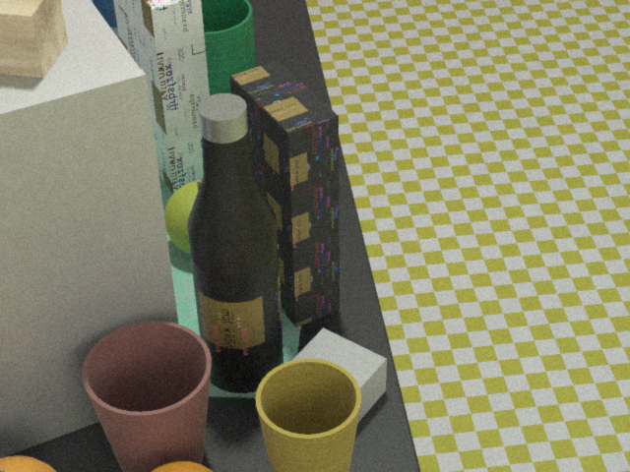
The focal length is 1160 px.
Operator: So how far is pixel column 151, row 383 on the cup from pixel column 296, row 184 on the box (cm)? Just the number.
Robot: 17
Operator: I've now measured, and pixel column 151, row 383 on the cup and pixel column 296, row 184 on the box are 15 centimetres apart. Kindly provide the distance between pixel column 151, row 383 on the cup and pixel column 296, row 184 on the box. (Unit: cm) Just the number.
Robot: 15
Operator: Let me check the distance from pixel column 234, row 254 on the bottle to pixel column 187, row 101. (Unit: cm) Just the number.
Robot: 21.9
